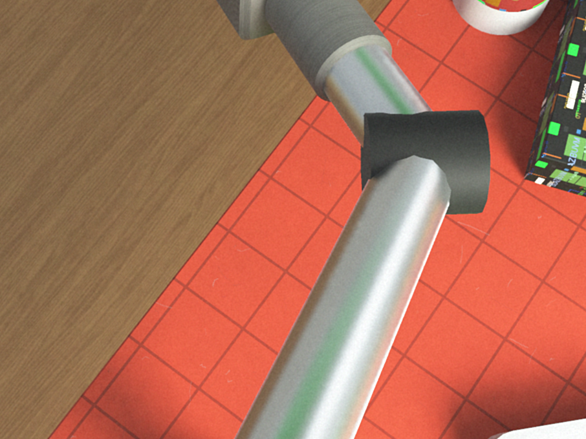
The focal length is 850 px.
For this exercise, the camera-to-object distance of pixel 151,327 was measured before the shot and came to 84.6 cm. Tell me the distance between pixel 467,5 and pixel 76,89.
123.1 cm
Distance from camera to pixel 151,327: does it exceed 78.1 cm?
yes
